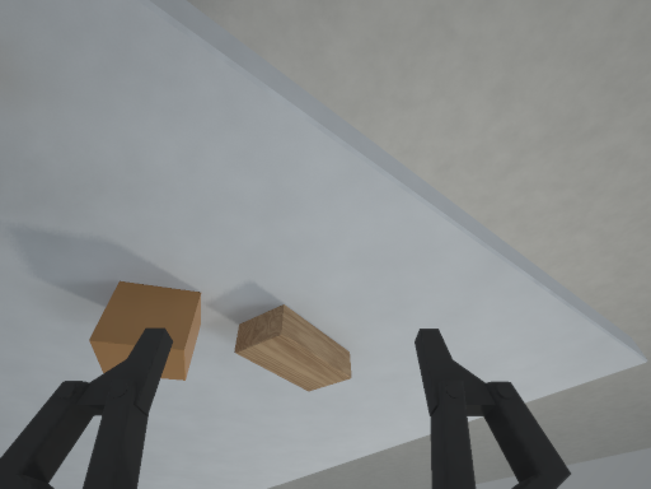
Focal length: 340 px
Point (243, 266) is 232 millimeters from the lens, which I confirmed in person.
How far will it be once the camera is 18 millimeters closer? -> 214 millimeters
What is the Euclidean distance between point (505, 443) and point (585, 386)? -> 2645 millimeters
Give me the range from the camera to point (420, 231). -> 212 millimeters
